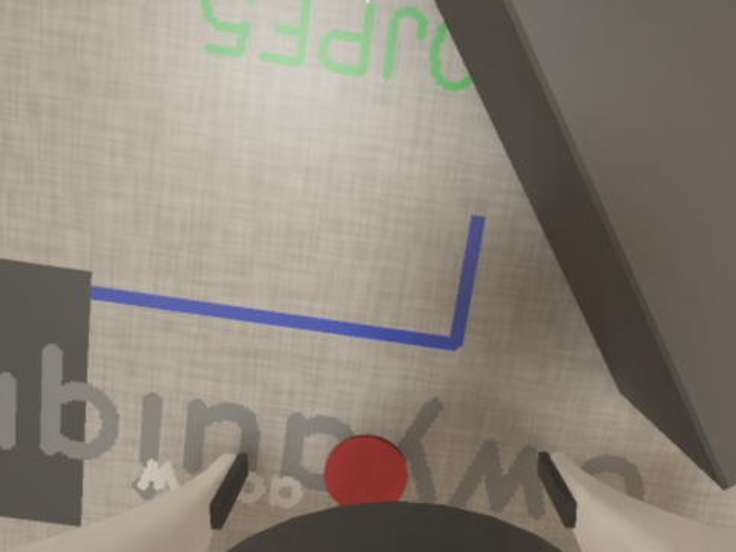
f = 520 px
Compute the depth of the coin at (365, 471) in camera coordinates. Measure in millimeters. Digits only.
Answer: 132
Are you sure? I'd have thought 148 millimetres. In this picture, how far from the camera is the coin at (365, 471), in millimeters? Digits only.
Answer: 132
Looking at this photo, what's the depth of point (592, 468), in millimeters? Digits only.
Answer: 132
